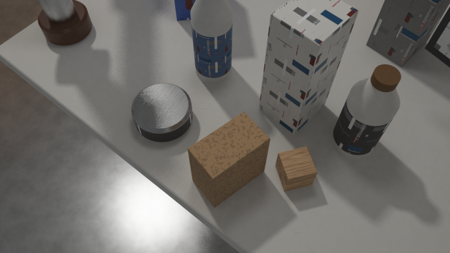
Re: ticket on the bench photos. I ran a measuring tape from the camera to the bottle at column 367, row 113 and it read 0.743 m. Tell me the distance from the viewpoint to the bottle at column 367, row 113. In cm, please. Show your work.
Depth = 74.3 cm (as stated)
So the depth is 74.3 cm.
